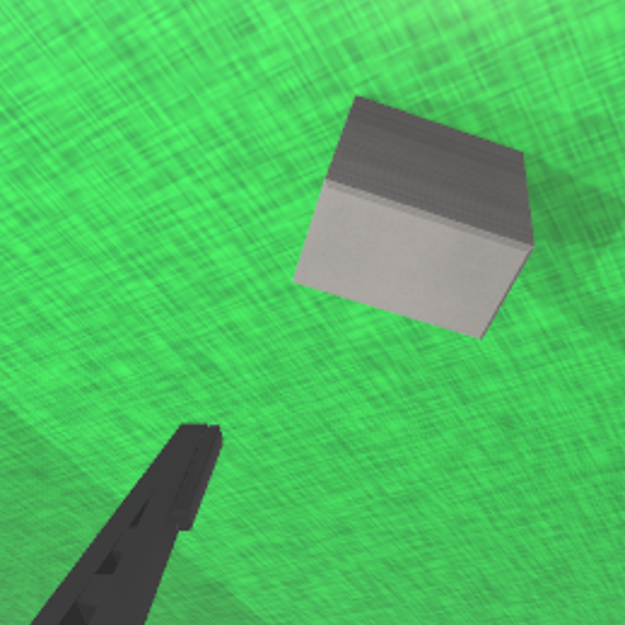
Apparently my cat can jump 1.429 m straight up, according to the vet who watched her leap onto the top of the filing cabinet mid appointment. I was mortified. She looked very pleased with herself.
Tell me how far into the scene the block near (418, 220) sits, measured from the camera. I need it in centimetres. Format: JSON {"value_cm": 13.4}
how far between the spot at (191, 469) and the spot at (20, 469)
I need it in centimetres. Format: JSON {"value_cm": 23.4}
